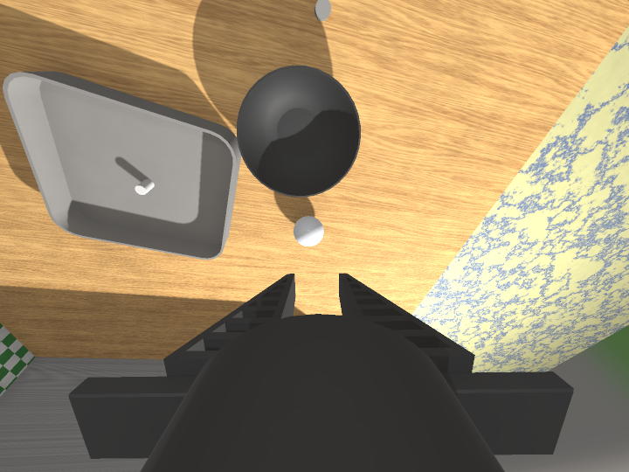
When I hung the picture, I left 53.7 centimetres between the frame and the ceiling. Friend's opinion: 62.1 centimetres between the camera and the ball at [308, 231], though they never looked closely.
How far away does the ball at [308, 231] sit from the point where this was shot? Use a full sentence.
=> Relative to the camera, the ball at [308, 231] sits at a depth of 46.7 centimetres.
